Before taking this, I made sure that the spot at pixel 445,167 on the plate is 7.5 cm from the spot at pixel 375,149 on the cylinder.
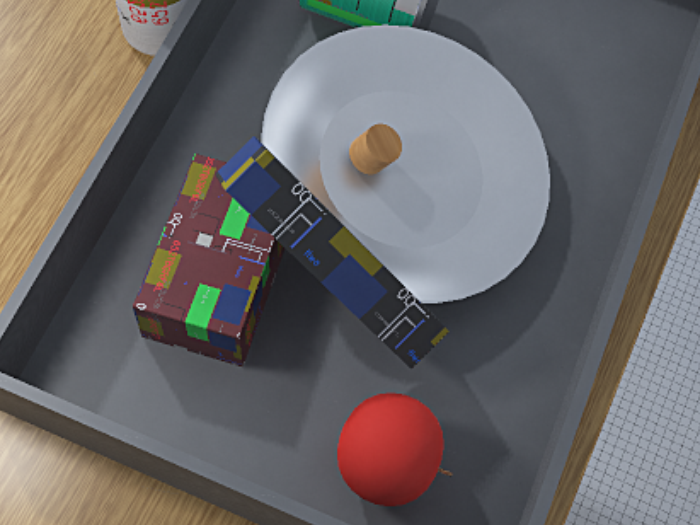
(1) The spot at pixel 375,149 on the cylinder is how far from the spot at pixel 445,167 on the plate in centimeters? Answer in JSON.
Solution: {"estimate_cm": 7.5}
